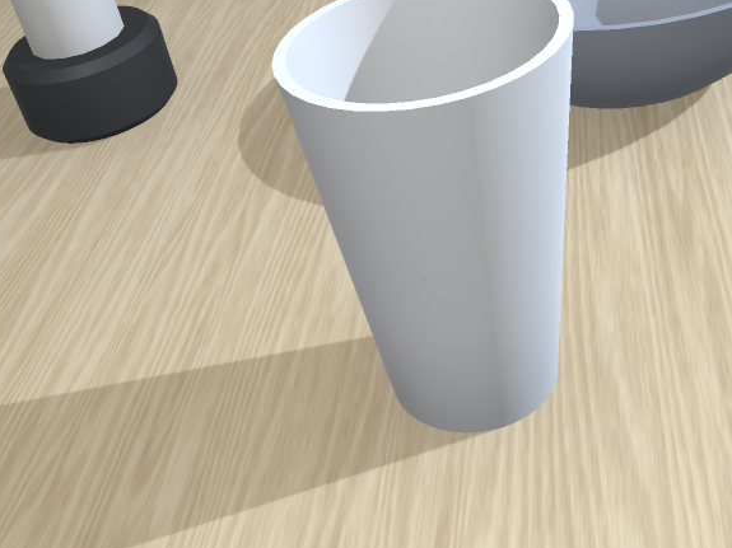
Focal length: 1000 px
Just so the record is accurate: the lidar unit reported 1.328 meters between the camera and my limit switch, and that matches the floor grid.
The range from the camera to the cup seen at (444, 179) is 0.202 meters.
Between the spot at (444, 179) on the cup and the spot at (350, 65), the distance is 0.056 meters.
